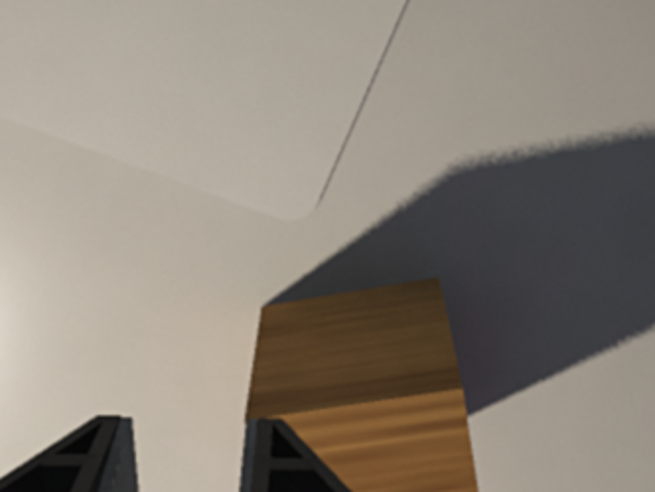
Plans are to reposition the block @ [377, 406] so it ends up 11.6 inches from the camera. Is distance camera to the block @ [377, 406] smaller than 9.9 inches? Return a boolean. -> true
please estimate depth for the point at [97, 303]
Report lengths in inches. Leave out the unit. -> 10.6
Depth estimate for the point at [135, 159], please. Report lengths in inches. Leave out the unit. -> 9.7
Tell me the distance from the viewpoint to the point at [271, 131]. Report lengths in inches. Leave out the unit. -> 9.5
